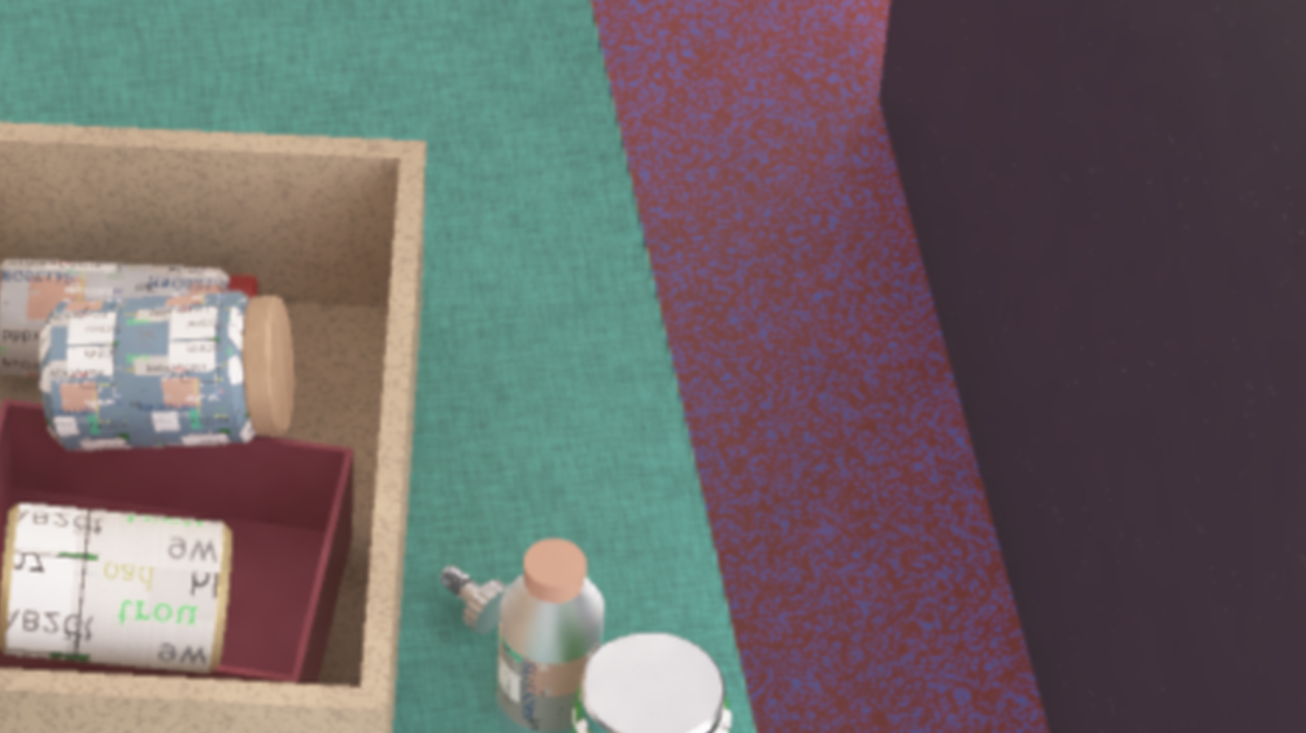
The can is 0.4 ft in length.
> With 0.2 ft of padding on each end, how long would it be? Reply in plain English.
Going by the figure you gave, it's 0.8 ft.
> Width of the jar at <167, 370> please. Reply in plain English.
0.3 ft
